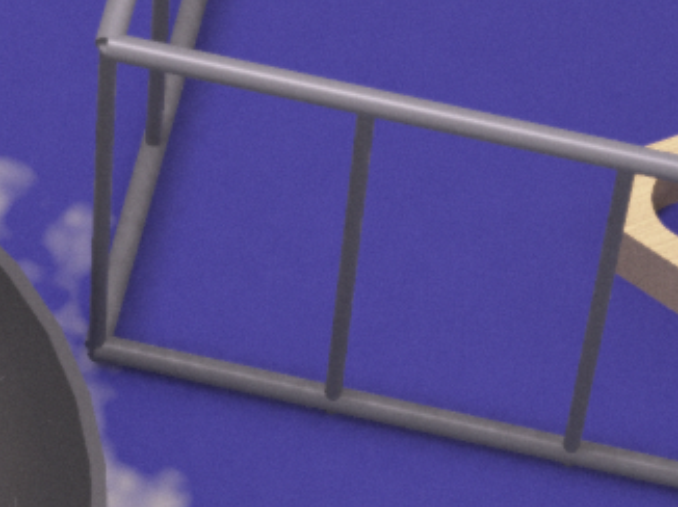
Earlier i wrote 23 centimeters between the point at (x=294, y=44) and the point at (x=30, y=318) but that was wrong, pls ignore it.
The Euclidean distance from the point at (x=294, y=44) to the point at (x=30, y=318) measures 11 centimeters.
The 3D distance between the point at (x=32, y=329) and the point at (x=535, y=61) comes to 15 centimeters.
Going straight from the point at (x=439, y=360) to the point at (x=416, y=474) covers 3 centimeters.
